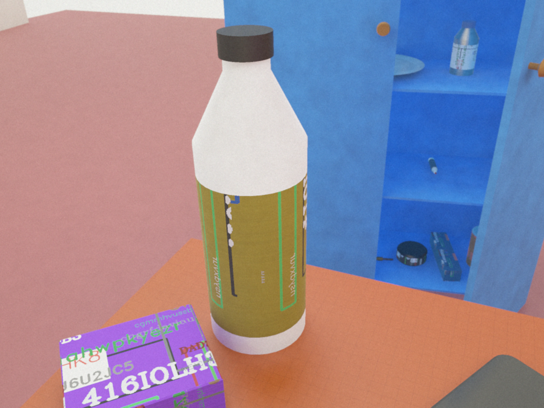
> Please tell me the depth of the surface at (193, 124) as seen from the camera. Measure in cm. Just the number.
247.5
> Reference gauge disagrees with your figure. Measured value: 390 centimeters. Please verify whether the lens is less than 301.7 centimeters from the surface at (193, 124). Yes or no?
No.
